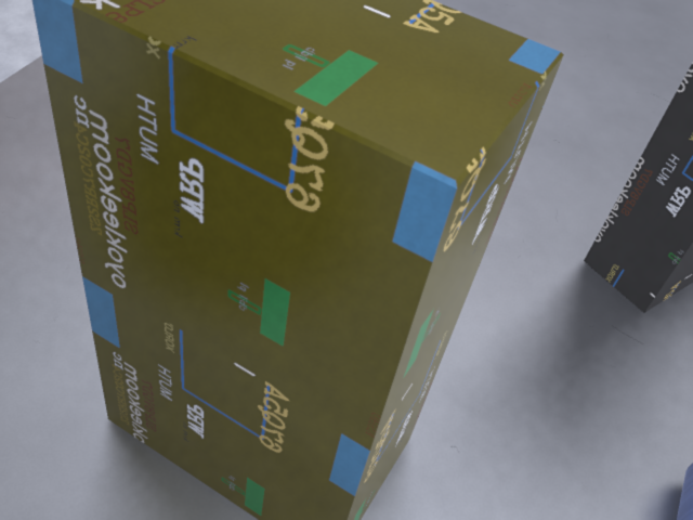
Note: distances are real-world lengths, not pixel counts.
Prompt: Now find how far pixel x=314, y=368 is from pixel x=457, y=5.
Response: My estimate is 43.3 cm.

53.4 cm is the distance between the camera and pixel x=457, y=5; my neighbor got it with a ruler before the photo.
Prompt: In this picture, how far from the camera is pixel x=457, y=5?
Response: 53.4 cm.

